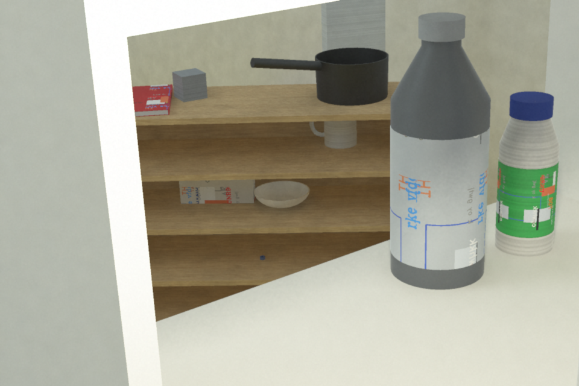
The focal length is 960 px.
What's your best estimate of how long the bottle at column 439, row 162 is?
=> 185 millimetres
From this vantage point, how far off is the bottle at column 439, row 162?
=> 616 millimetres
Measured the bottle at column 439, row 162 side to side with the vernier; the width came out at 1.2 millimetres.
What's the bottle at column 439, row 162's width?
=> That 1.2 millimetres doesn't fit this picture. I'd estimate 64 millimetres.
